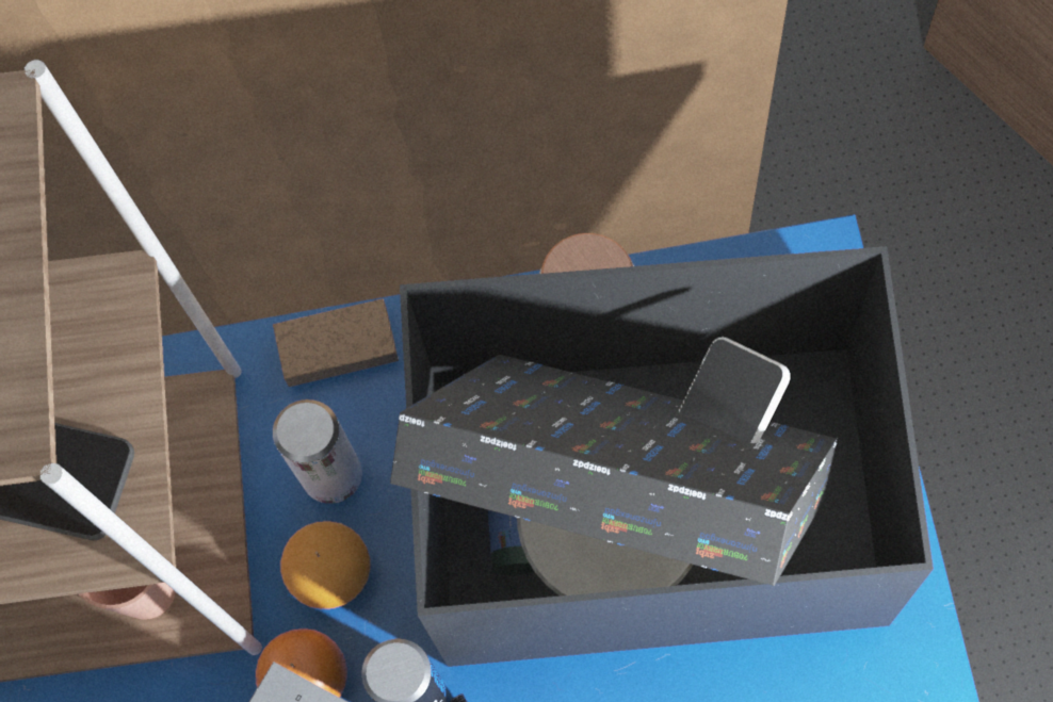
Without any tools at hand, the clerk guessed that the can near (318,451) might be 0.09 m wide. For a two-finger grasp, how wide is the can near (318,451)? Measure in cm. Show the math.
Depth ≈ 136.1 cm
Endpoints: (291, 469), (344, 434)
Apparent span = √((344 − 291)² + (469 − 434)²) = 64 px
Focal length ≈ 1690 px
Actual span = depth × apparent span ÷ focal length = 136.1 × 64 ÷ 1690 = 5.2 cm
